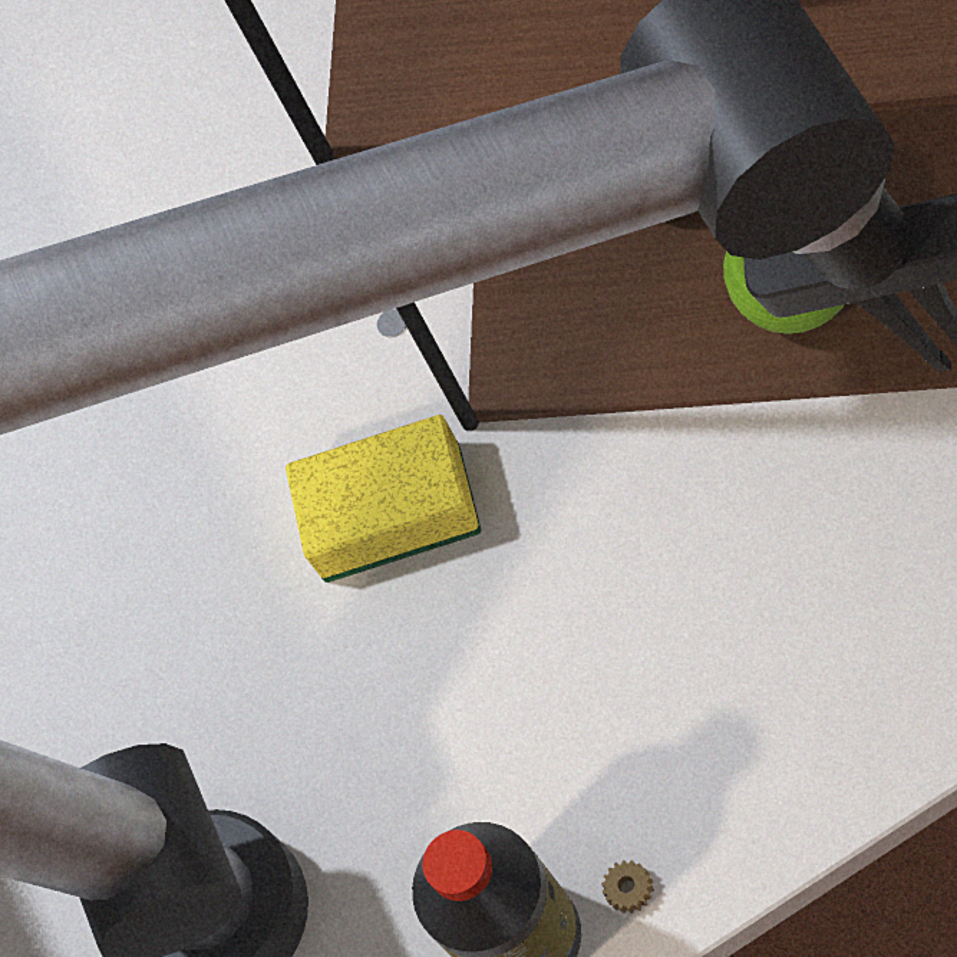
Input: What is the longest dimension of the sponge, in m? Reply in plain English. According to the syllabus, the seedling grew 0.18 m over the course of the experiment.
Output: The overall length of the sponge works out to 0.097 m.
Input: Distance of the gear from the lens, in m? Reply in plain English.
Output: Relative to the camera, the gear sits at a depth of 1.203 m.
